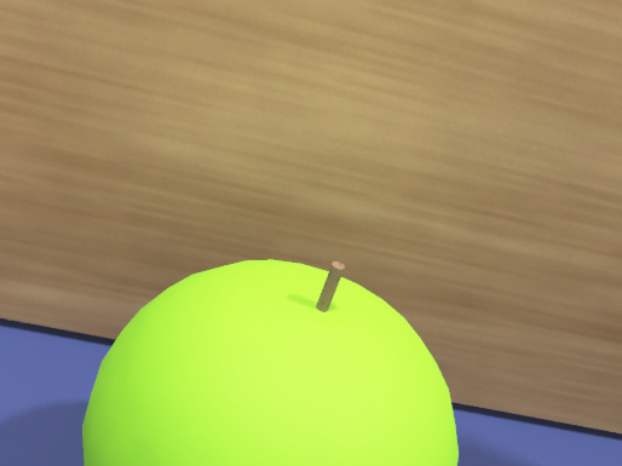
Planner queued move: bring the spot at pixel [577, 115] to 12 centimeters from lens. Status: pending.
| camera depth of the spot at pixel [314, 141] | 27 centimeters |
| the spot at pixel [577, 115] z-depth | 27 centimeters |
